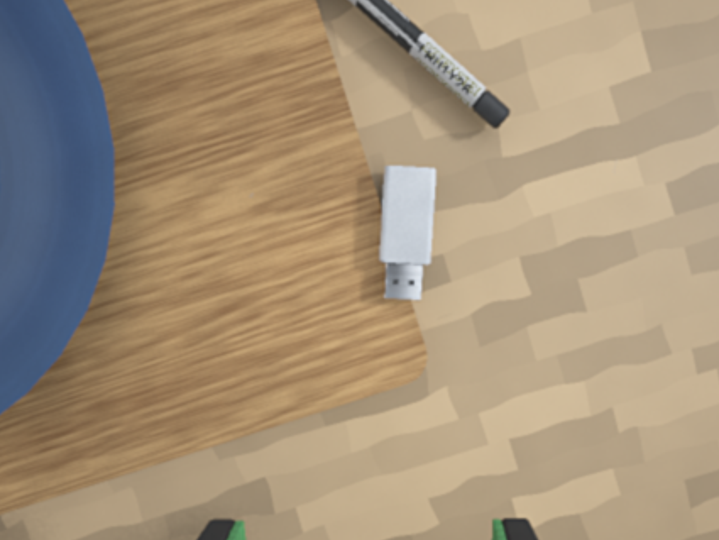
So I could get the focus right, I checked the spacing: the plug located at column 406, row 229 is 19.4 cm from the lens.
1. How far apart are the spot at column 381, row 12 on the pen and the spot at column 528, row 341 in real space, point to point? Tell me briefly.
13.2 cm
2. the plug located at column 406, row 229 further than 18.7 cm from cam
Yes
